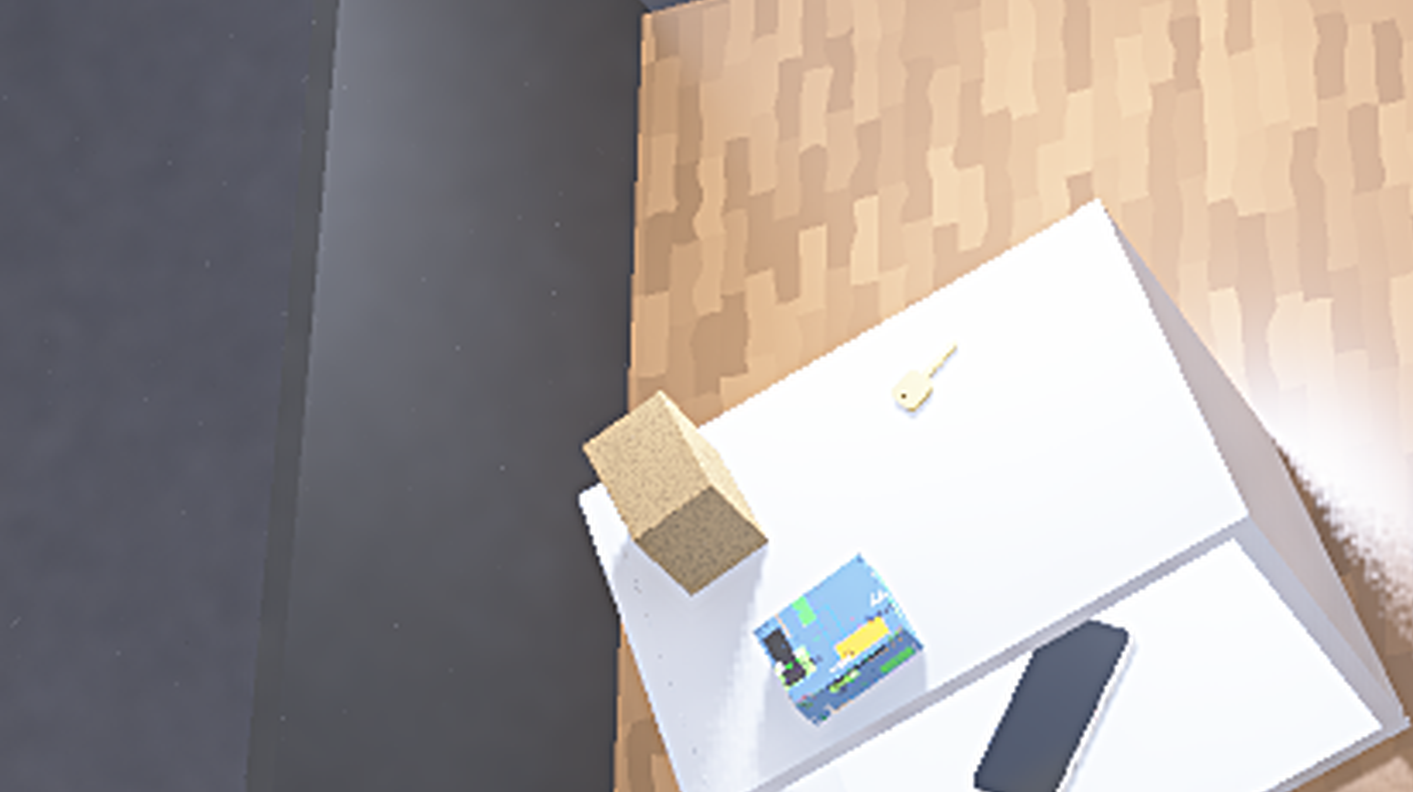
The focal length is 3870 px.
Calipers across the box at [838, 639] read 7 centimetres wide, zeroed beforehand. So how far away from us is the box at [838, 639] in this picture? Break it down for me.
True span = 7.0 cm, as given
Edges: (784, 678), (892, 599)
Span in pixels = √((892 − 784)² + (678 − 599)²) = 134 px
Depth = focal length × true span ÷ span in pixels = 3870 × 7.0 ÷ 134 = 202.2 cm
